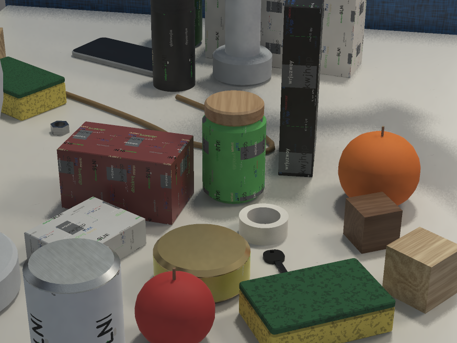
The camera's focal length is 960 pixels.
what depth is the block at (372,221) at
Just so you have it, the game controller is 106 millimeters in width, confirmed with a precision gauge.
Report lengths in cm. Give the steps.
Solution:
Actual size ≈ 5.6 cm
Edge pixels: (343, 227), (402, 217)
Size in pixels = √((402 - 343)² + (227 - 217)²) = 60 px
Depth = focal length × actual size / size in pixels = 960 × 5.6 / 60 = 89.6 cm
